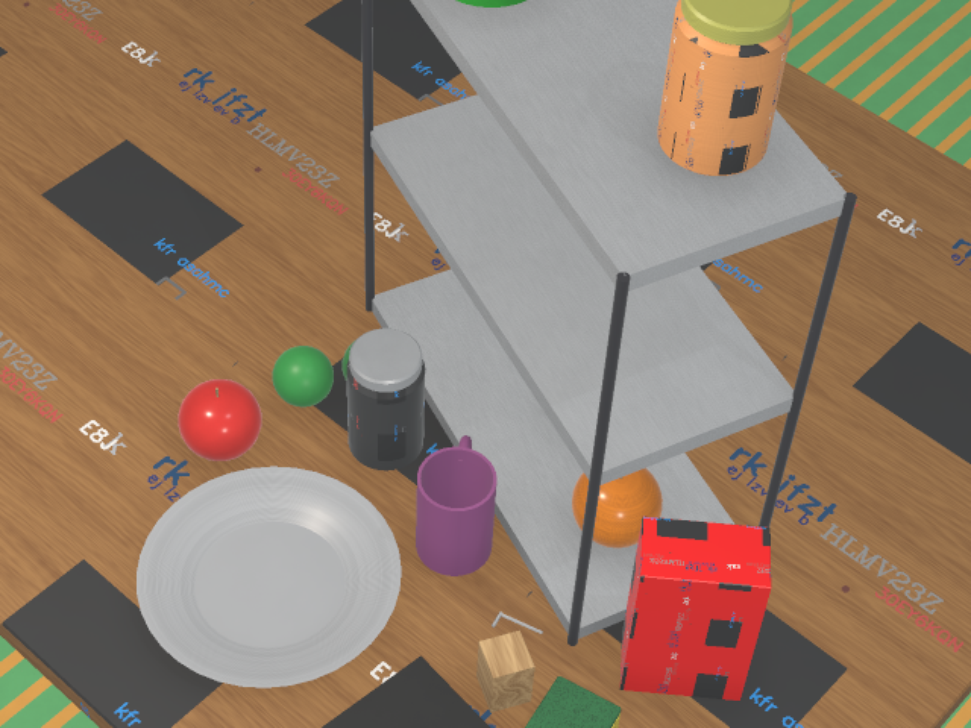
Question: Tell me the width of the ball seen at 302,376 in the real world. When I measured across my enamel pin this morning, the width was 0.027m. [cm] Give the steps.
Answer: Distance from the camera ≈ 175.3 cm
Endpoints: (272, 376), (333, 376)
Span in pixels = 333 - 272 = 61 px
Focal length ≈ 1920 px
True span = distance from the camera × span in pixels / focal length = 175.3 × 61 / 1920 = 5.6 cm
